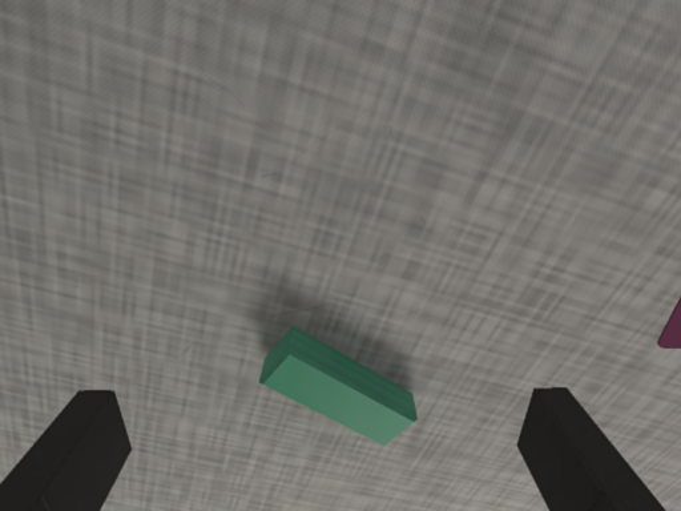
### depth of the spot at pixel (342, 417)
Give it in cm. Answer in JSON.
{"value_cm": 15}

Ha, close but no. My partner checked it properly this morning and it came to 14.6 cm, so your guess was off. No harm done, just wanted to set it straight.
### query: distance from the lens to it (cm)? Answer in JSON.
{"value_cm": 14.6}

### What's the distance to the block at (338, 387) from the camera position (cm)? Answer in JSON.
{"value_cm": 13.9}

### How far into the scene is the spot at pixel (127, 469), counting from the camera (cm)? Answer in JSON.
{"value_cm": 18.7}

